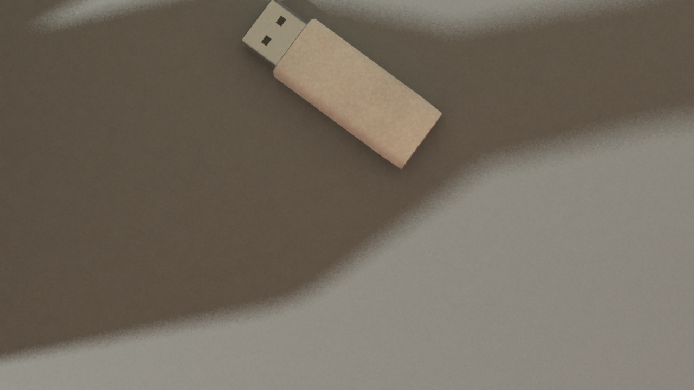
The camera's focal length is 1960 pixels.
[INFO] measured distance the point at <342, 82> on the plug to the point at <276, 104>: 2 cm
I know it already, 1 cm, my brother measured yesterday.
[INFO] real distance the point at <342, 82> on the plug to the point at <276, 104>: 1 cm
